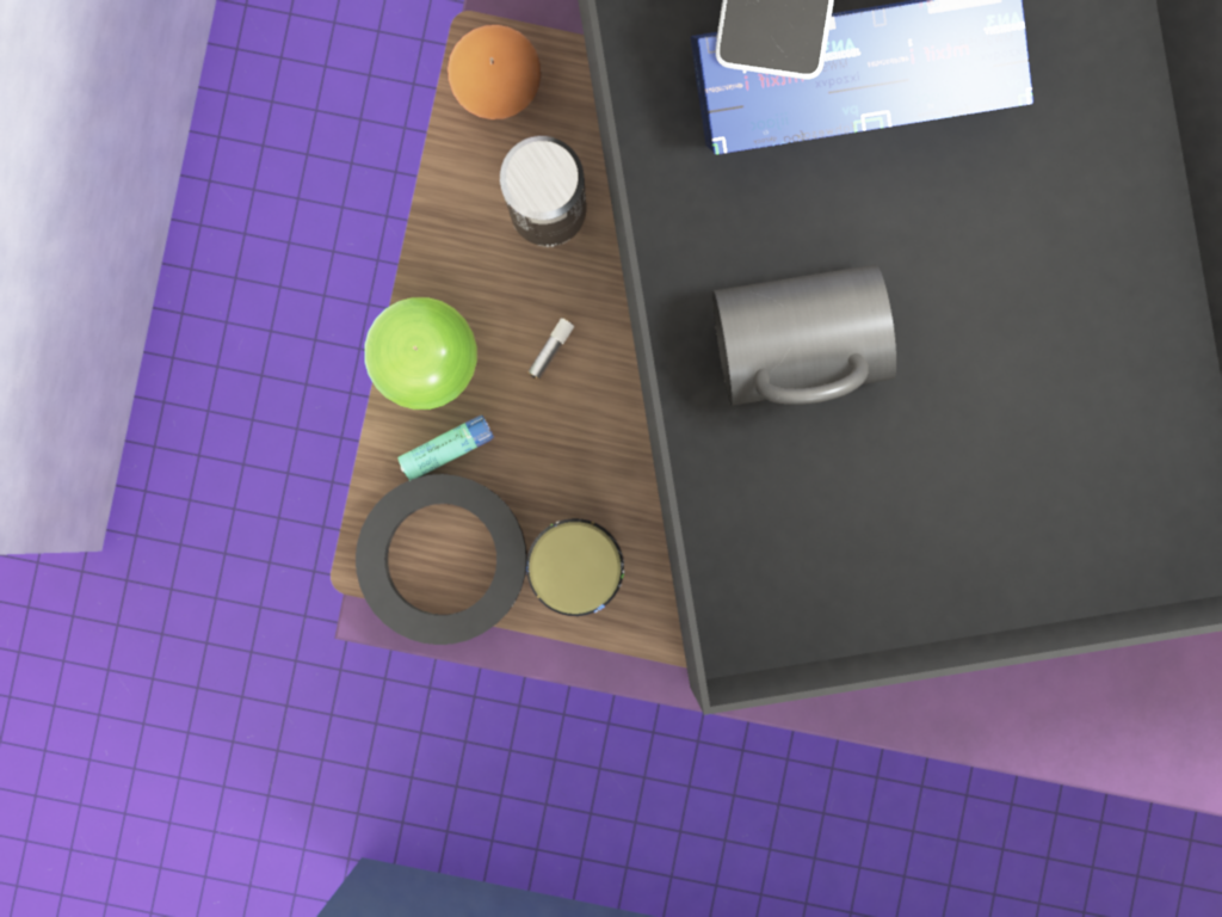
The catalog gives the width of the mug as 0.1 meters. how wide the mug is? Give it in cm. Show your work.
Actual span = 10.0 cm (your figure)
No estimate is needed, so the answer is 10.0 cm.
